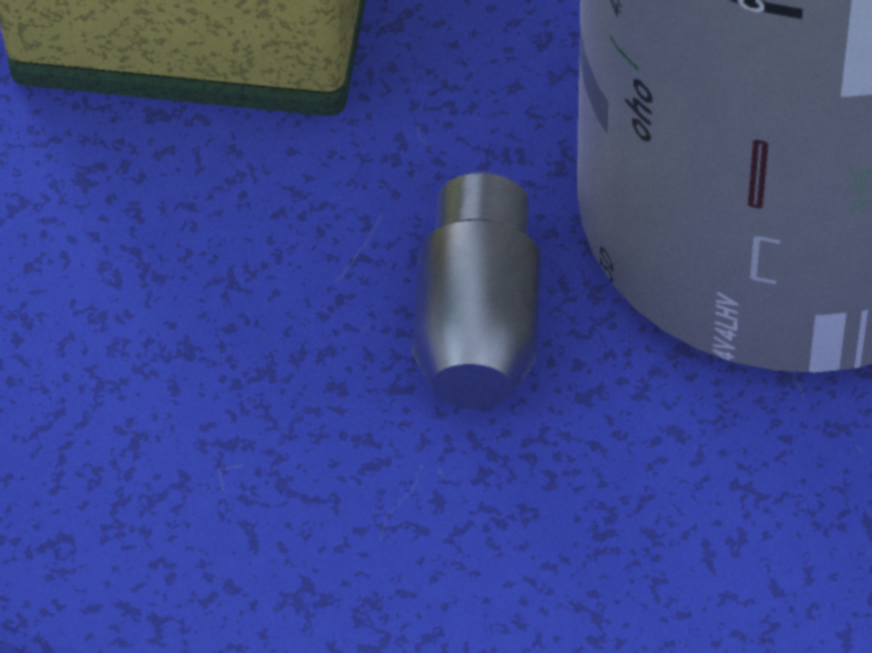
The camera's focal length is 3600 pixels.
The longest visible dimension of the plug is 41 mm.
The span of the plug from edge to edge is 20 mm.
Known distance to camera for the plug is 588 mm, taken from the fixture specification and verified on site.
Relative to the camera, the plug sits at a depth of 588 mm.
